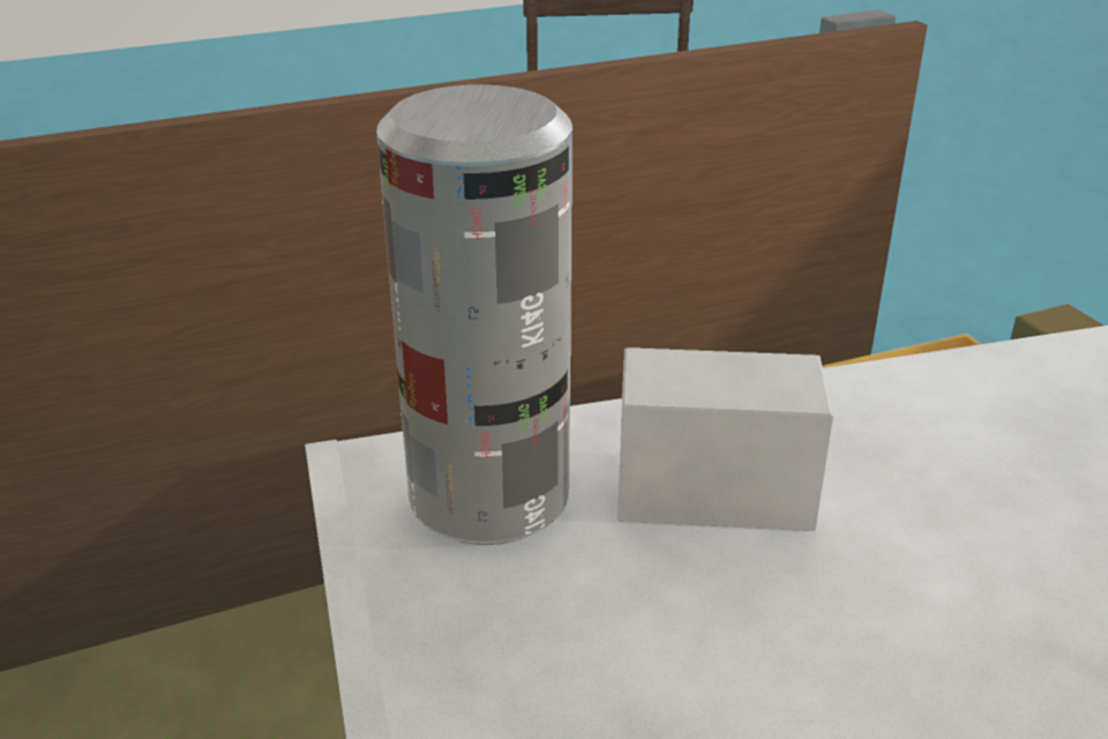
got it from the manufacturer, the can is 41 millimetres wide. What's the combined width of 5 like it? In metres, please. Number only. 0.205
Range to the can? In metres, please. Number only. 0.25
